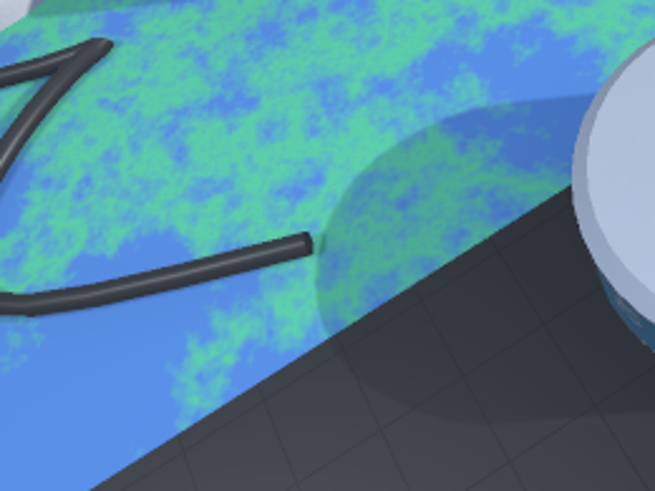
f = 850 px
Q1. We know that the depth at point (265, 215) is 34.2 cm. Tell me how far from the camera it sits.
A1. 34.2 cm.

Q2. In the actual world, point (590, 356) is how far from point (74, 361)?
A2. Around 19.3 cm.

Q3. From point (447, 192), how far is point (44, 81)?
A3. Around 21 cm.

